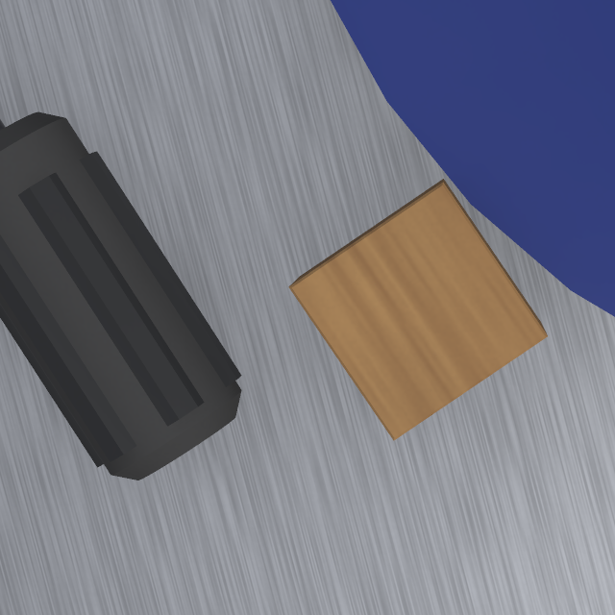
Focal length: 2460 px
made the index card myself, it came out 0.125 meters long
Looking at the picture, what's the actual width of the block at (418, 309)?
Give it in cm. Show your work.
Distance ≈ 36.9 cm
Endpoints: (340, 363), (496, 257)
Size in the image = √((496 − 340)² + (363 − 257)²) = 189 px
Physical size = distance × size in the image / focal length = 36.9 × 189 / 2460 = 2.8 cm
